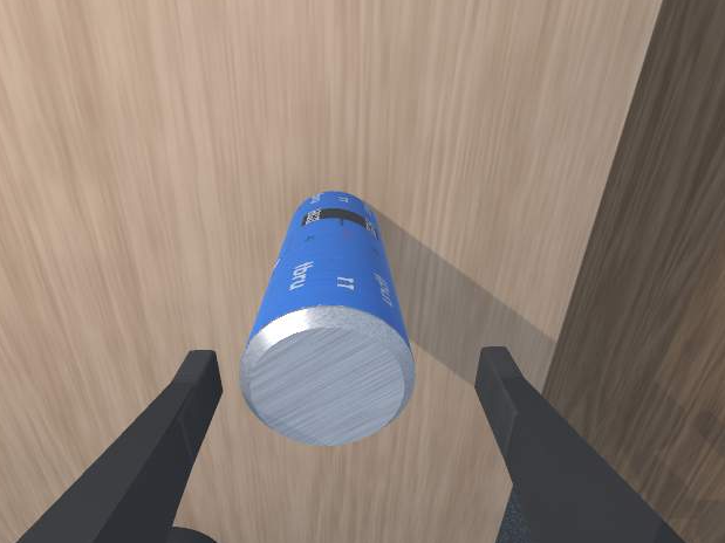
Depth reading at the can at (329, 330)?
~10.4 centimeters.

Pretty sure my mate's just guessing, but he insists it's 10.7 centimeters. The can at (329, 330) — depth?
~10.4 centimeters.

